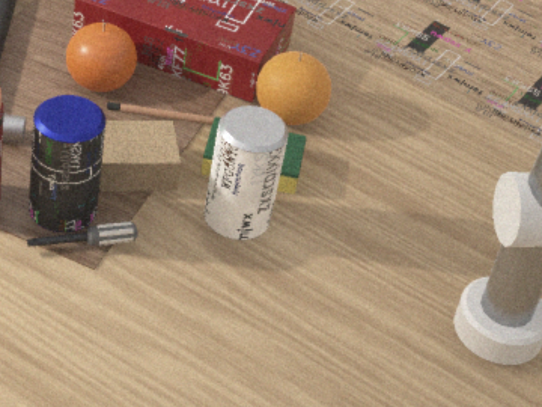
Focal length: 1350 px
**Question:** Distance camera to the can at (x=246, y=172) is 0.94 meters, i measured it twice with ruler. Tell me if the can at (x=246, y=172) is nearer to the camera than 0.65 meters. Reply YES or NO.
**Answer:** NO

